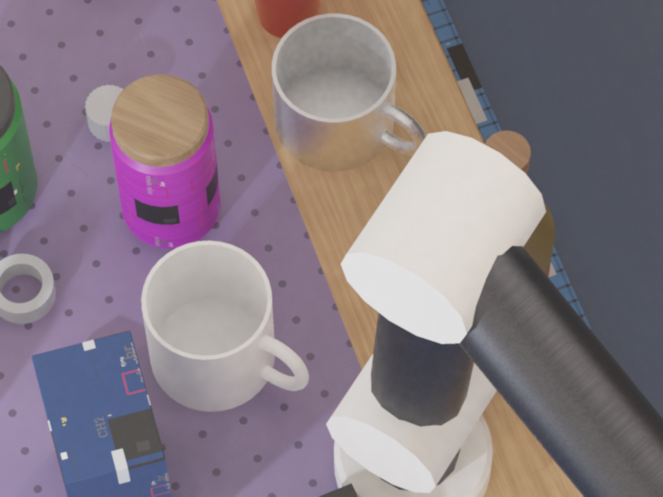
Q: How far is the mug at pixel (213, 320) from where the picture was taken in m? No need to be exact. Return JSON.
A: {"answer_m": 2.1}
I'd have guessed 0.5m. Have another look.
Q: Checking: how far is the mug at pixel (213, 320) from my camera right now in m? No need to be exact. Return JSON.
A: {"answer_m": 2.1}
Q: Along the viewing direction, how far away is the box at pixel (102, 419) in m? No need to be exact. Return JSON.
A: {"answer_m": 1.8}
